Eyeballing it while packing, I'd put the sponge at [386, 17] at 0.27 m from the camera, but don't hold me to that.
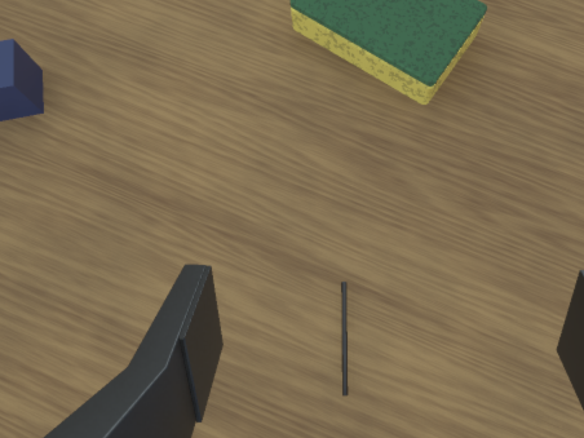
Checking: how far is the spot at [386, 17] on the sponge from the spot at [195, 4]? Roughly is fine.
I'd say 0.14 m.

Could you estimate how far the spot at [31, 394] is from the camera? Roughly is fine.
0.29 m from the camera.

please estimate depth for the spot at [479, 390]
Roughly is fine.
It's roughly 0.27 m from the lens.

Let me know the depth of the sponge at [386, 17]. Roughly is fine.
Its depth is about 0.31 m.

